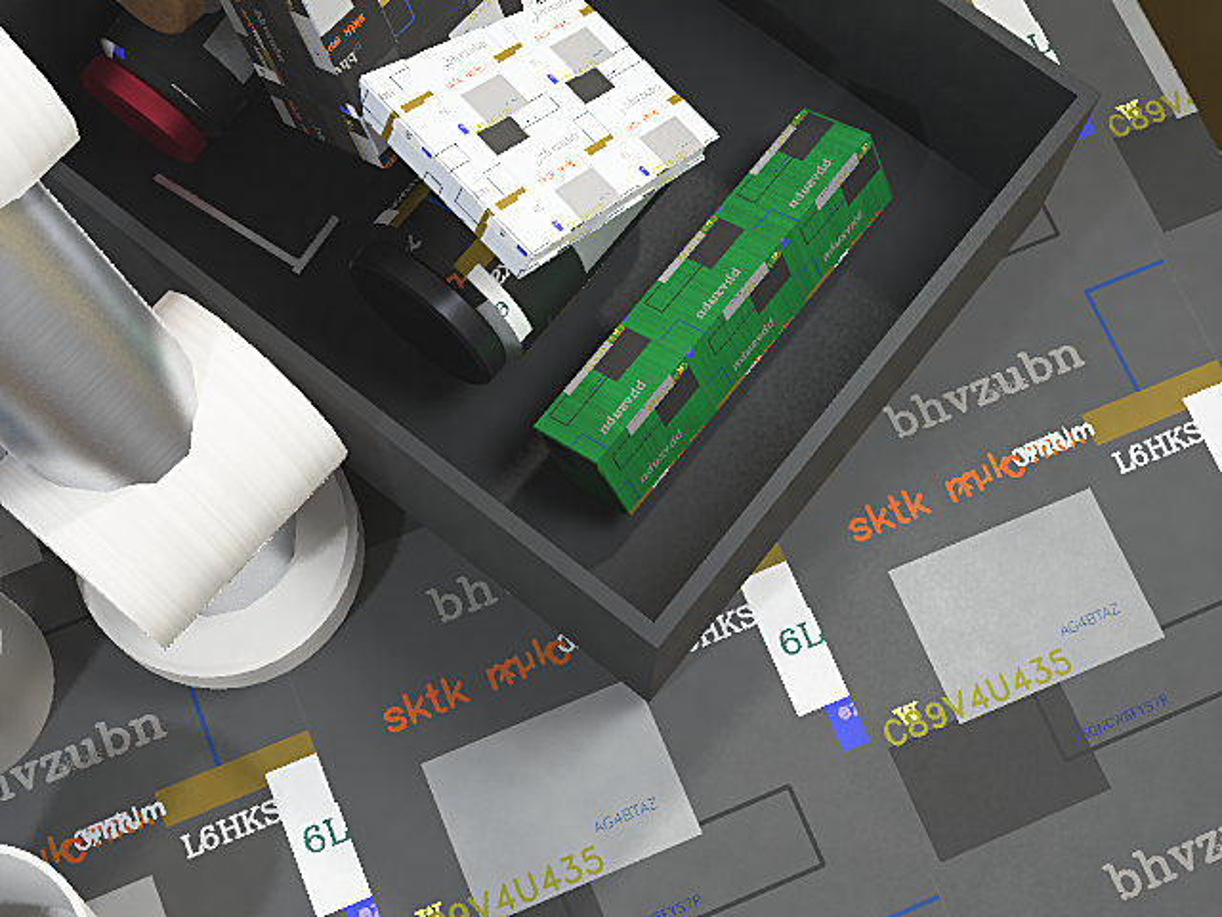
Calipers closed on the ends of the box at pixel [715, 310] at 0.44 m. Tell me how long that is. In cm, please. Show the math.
True span ≈ 44.0 cm (given)
Answer: 44.0 cm
